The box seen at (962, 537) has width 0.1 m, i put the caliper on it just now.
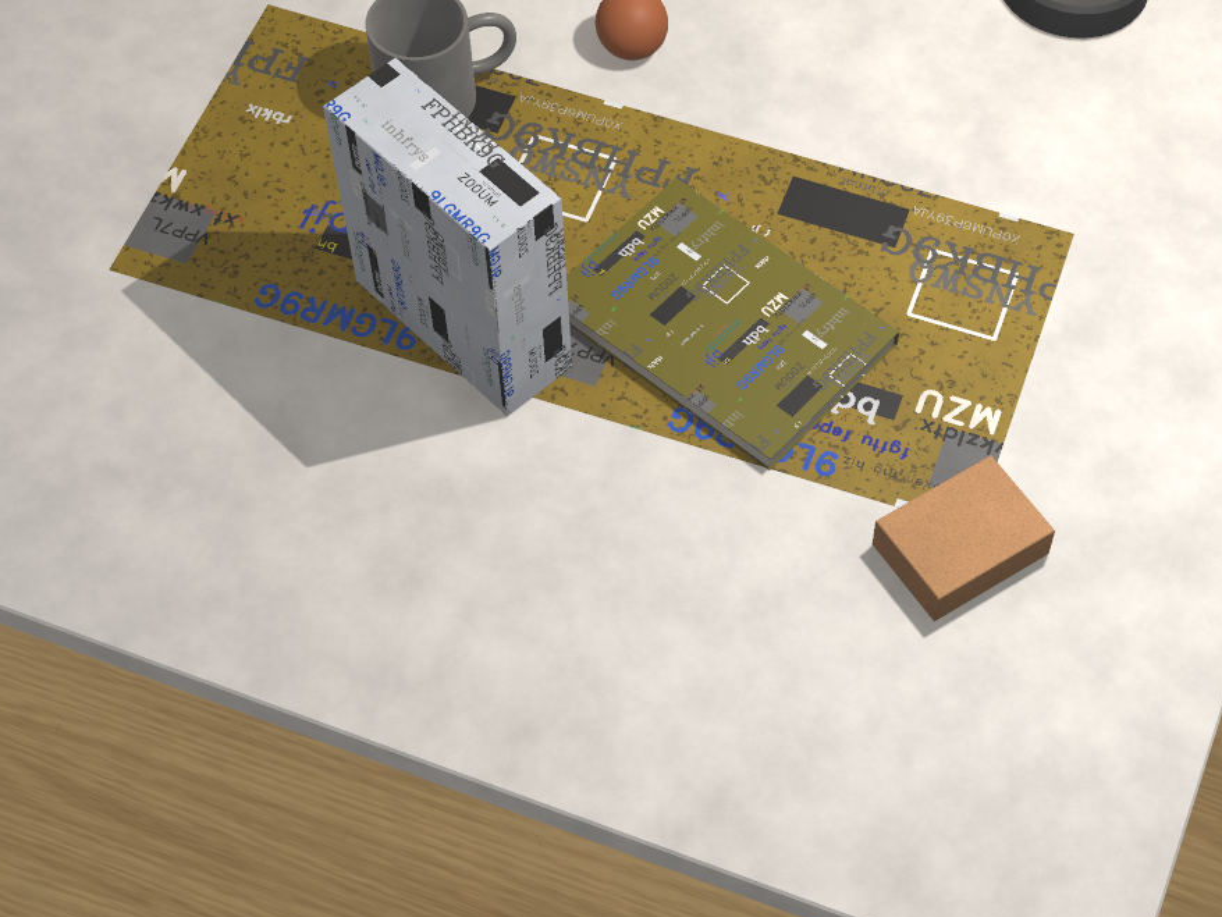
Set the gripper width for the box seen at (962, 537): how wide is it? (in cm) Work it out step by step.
Physical size = 10.0 cm (as stated)
Answer: 10.0 cm
